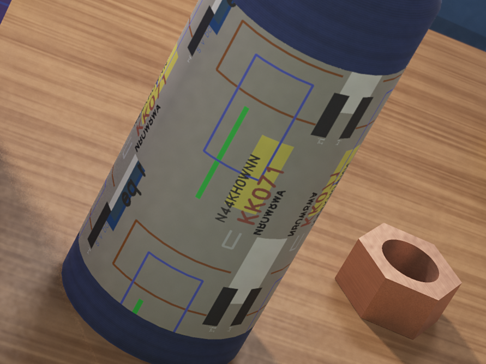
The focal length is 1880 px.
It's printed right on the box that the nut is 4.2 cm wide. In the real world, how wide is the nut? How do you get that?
Physical span ≈ 4.2 cm (from the question)
So the width is 4.2 cm.
